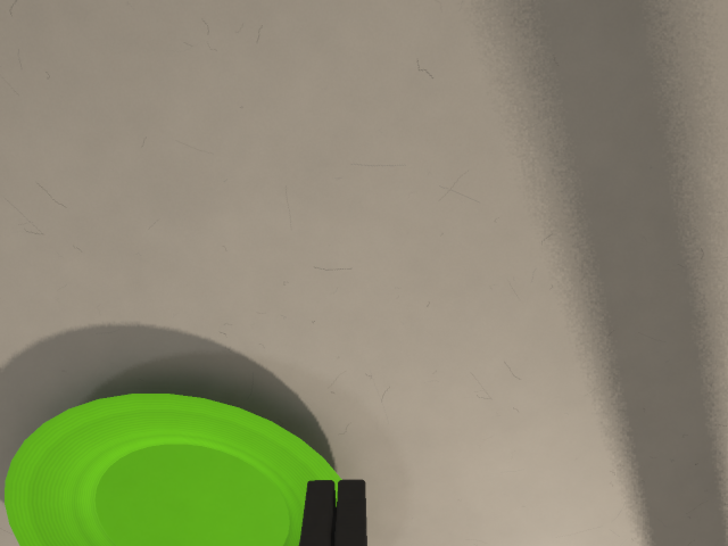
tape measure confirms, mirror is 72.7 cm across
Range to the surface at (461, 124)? Estimated at 18.8 cm.
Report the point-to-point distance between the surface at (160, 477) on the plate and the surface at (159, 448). Roughly 2.2 cm in a straight line.
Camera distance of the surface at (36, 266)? 21.6 cm.
